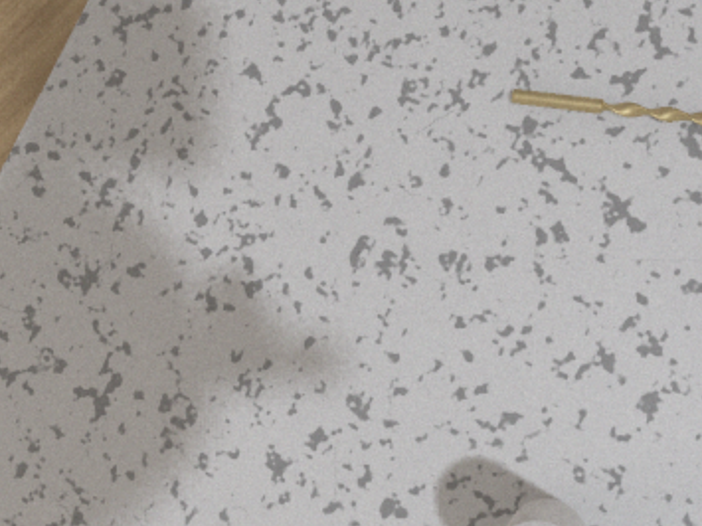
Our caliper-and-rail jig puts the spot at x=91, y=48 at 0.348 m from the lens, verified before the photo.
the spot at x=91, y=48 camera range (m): 0.348
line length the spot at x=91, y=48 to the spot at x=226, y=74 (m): 0.056
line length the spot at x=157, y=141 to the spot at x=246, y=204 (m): 0.043
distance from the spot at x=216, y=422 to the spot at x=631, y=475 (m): 0.135
